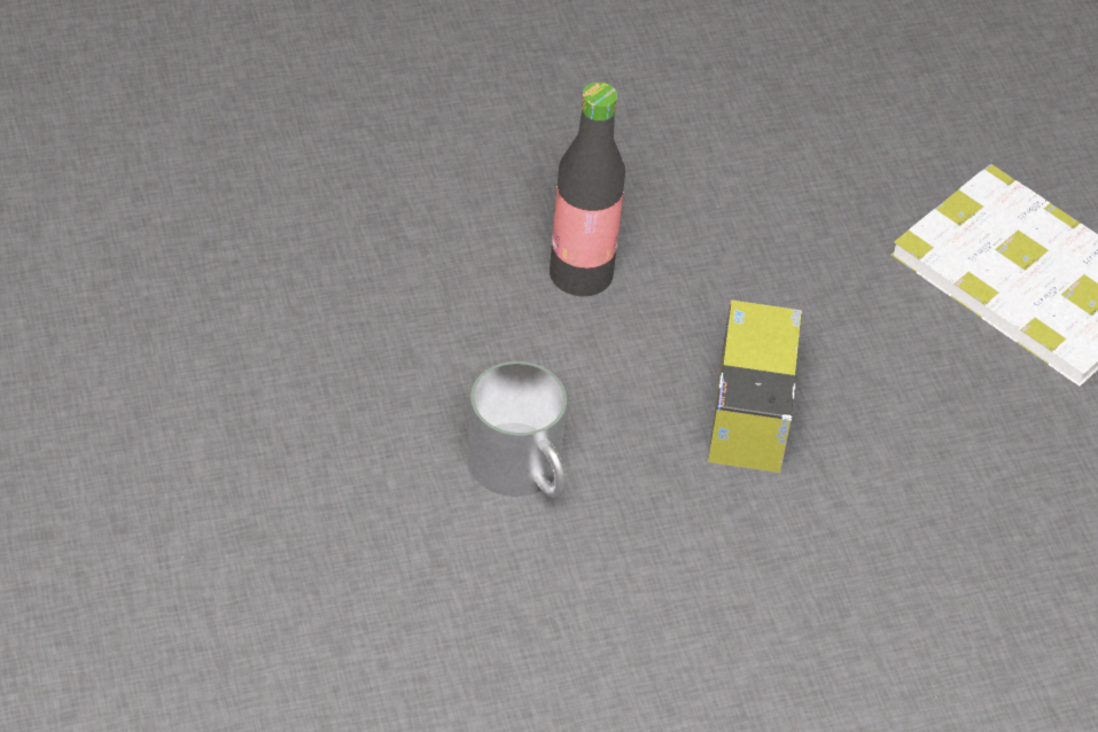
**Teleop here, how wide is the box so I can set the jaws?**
6 centimeters

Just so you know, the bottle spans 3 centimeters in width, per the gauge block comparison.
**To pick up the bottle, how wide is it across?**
3 centimeters

